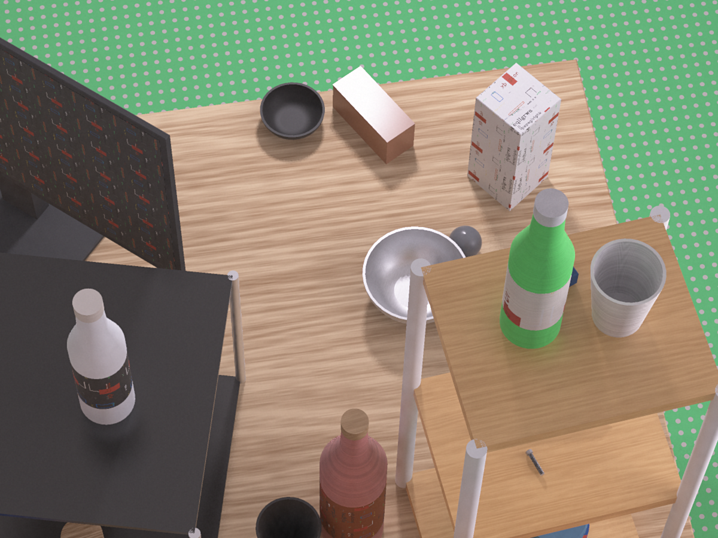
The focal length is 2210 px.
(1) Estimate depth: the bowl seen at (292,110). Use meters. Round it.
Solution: The range from the camera to the bowl seen at (292,110) is 2.9 m.
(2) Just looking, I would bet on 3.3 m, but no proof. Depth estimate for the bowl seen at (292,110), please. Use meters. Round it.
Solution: The bowl seen at (292,110) has a depth from the camera of 2.9 m.
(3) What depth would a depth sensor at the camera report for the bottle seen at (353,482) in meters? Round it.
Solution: The camera sees the bottle seen at (353,482) at a depth of 2.4 m.
